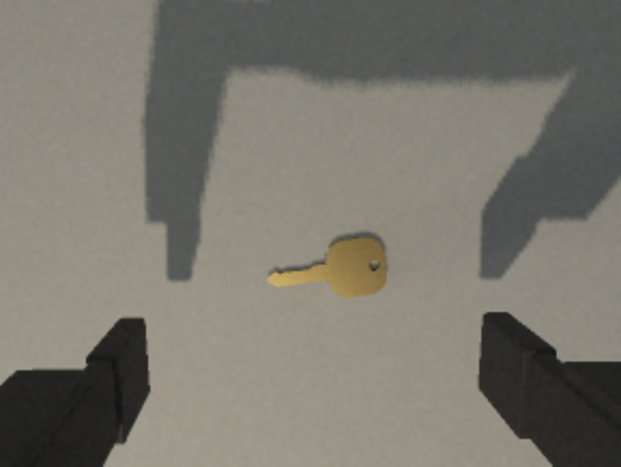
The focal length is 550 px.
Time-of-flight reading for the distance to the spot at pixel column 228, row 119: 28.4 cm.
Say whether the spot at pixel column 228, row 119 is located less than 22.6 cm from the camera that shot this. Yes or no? no
